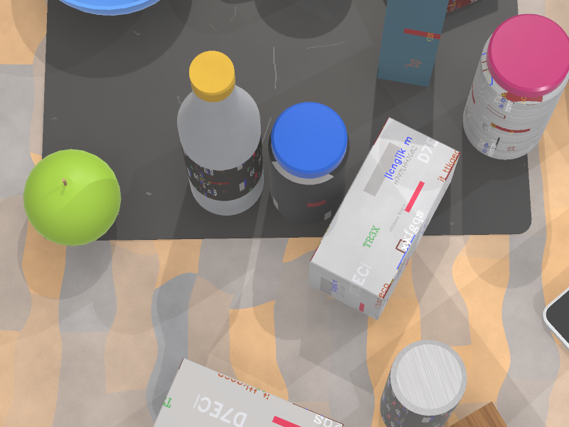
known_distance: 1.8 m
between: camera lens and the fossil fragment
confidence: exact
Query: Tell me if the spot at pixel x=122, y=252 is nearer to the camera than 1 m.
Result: No
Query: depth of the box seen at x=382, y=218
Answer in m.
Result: 1.11 m
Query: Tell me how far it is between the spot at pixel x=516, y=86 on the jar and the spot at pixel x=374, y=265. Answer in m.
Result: 0.17 m
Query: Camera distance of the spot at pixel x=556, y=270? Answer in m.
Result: 1.17 m
